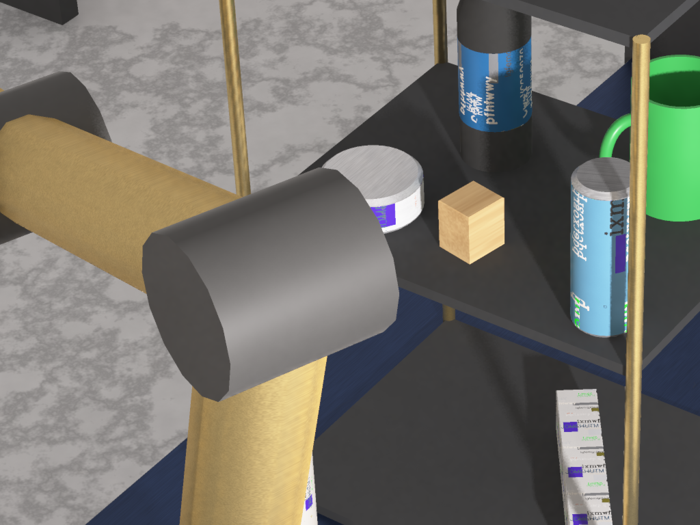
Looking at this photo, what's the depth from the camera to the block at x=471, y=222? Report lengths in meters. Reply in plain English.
Looks like 2 metres.
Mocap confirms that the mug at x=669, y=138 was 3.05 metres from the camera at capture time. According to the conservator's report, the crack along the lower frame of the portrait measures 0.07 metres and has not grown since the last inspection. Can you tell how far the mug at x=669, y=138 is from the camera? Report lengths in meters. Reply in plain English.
You said it's 3.05 metres.
